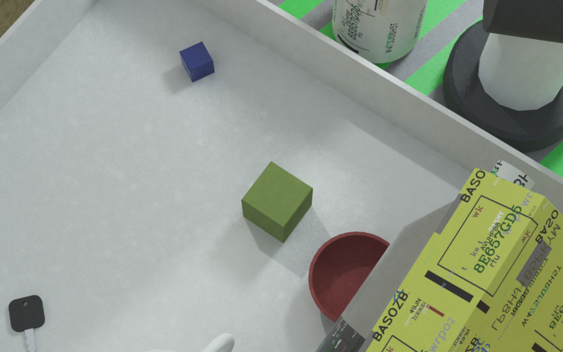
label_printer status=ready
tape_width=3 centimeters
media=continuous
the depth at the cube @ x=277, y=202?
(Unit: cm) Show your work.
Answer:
Real span ~ 5.2 cm
Opposite edges: (252, 184), (301, 218)
Span in the image = sqrt((301 - 252)**2 + (218 - 184)**2) = 60 px
Focal length ~ 920 px
Depth = focal length * real span / span in the image = 920 * 5.2 / 60 = 79.7 cm
